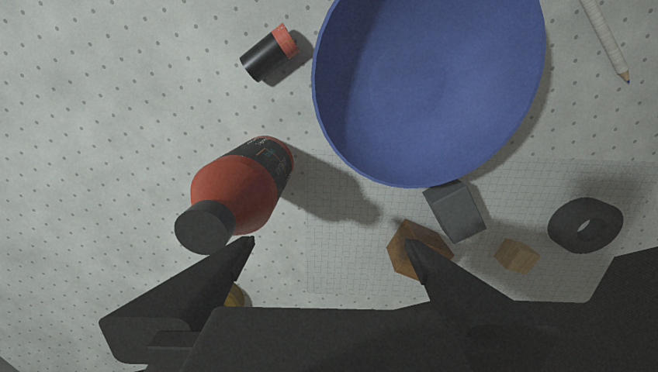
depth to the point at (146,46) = 23.1 cm
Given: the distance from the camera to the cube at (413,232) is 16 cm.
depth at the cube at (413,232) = 16 cm
